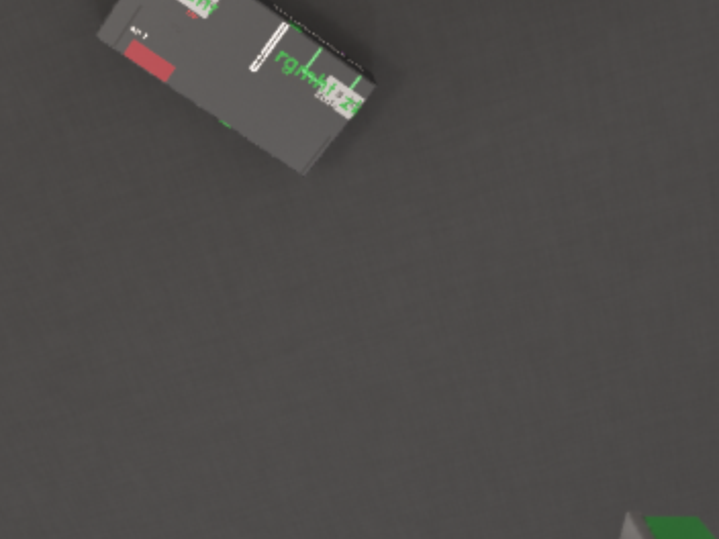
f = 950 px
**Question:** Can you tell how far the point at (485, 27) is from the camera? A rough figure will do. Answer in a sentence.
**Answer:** The z-distance from the camera to the point at (485, 27) is 39 cm.

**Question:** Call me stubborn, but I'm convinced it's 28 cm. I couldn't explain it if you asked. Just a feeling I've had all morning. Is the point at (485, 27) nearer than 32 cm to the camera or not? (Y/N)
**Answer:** N

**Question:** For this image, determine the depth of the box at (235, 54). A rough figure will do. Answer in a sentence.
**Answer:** The distance between the lens and the box at (235, 54) is 36 cm.

